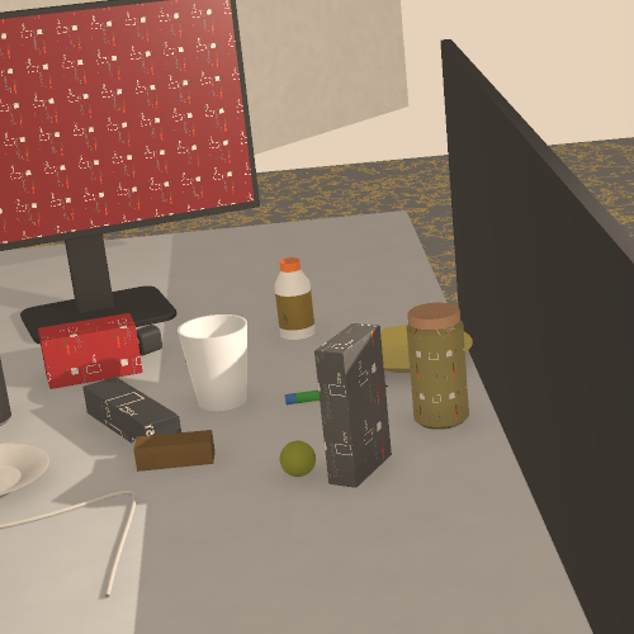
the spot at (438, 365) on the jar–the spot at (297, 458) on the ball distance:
0.7 feet
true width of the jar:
0.2 feet
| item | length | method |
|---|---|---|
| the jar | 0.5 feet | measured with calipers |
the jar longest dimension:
0.5 feet
